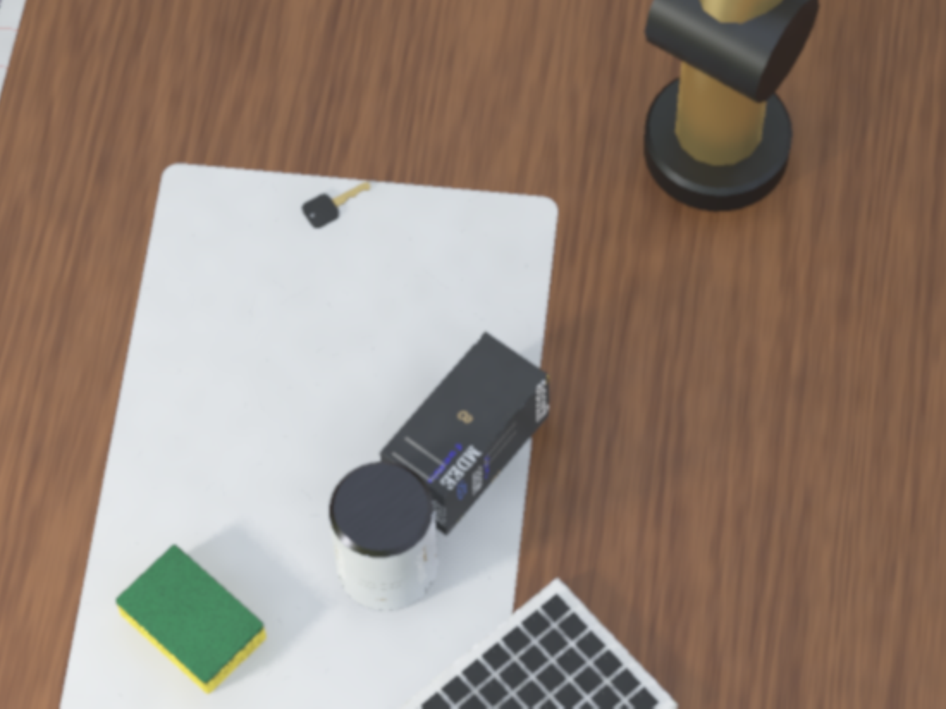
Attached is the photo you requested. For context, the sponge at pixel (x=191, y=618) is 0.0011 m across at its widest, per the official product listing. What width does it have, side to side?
Roughly 0.06 m. The 0.0011 m figure must have the wrong number or unit.
